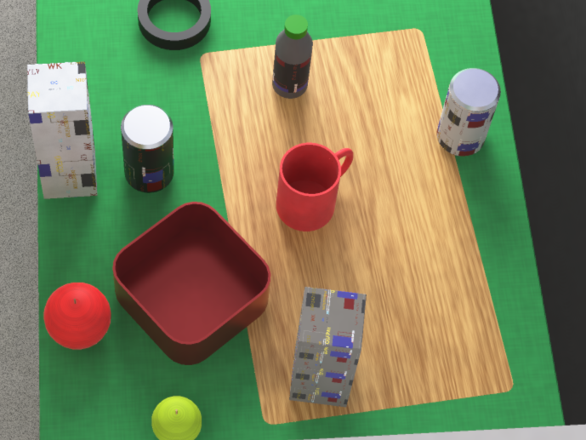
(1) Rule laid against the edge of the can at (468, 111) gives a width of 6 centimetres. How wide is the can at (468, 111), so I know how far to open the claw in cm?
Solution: 6 centimetres.
